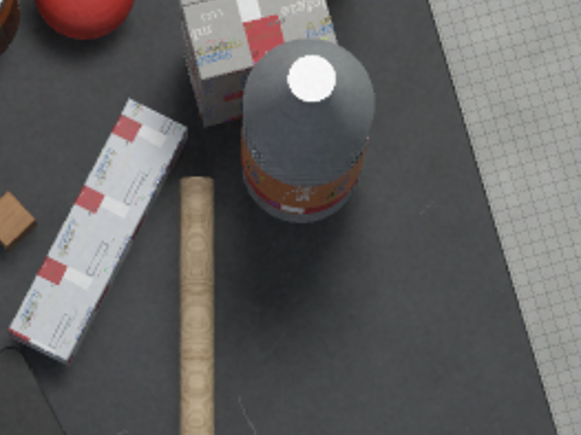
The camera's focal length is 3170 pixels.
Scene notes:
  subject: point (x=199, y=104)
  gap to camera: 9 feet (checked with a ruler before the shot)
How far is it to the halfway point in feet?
4.5 feet
